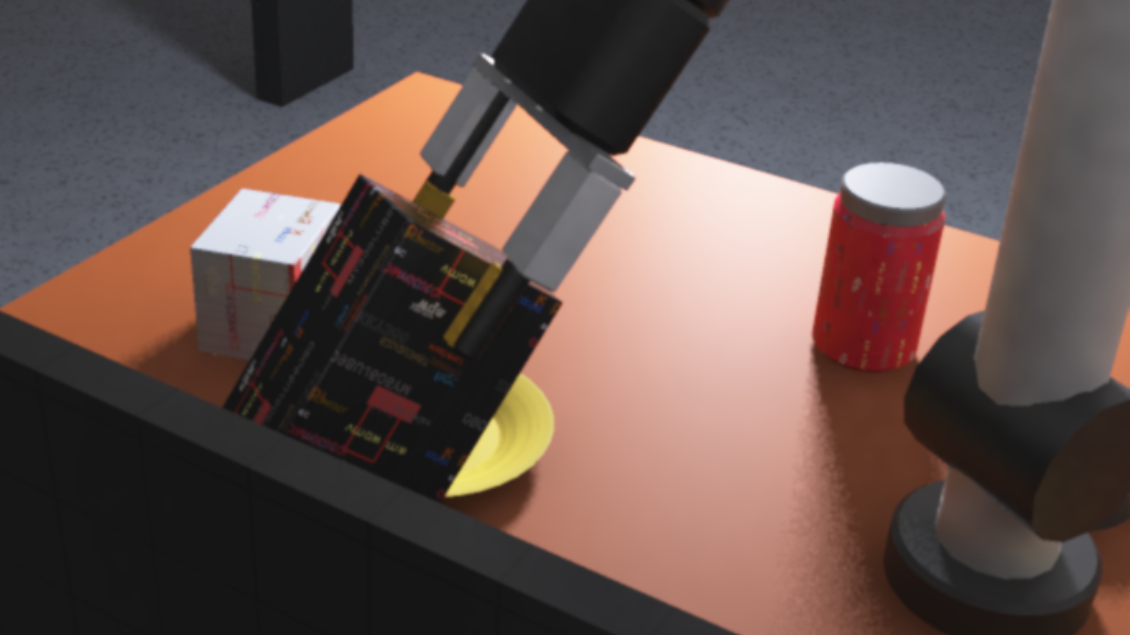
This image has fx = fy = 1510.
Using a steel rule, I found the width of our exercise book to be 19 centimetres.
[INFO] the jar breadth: 7.4 centimetres
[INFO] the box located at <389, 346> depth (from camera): 55.6 centimetres
